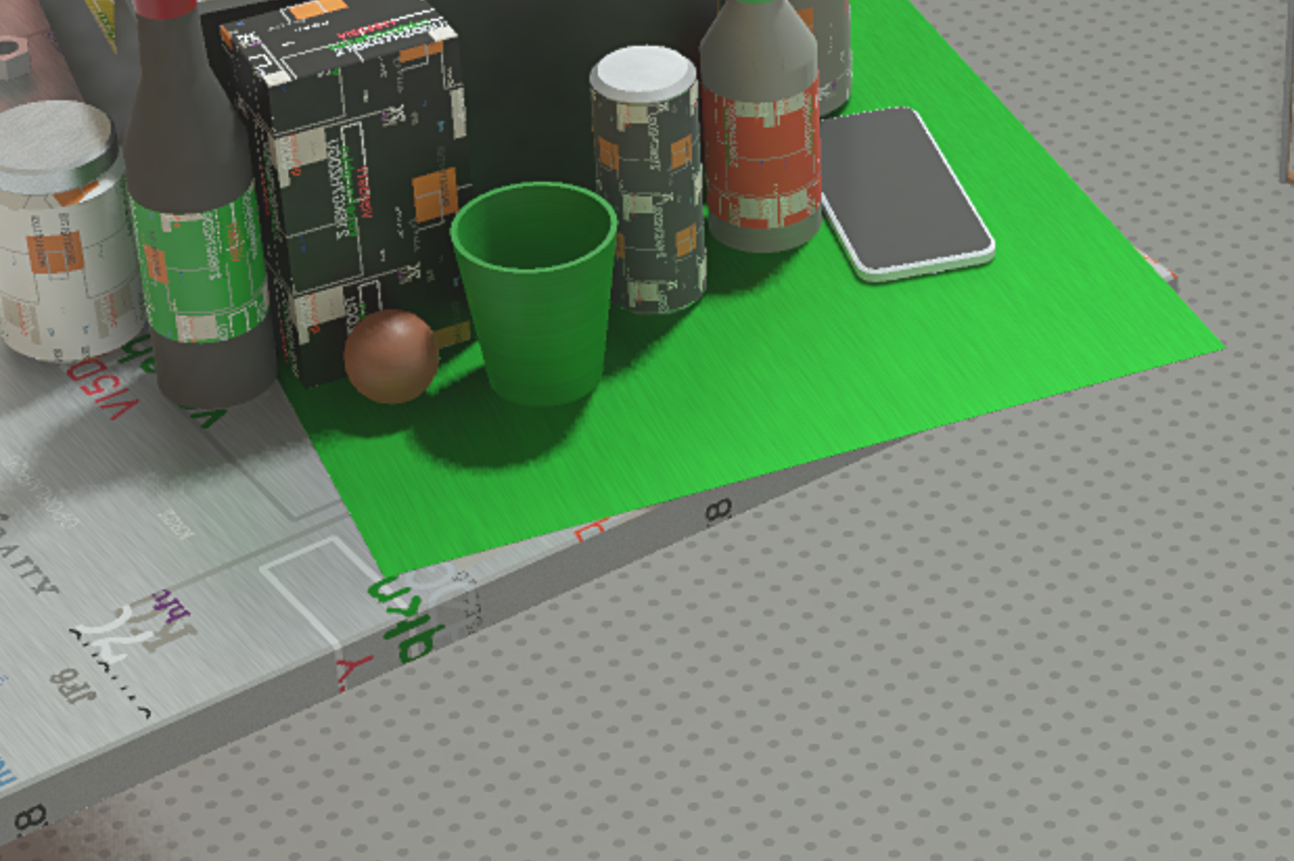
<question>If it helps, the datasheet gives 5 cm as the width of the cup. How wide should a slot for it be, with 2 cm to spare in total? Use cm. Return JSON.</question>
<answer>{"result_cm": 7}</answer>
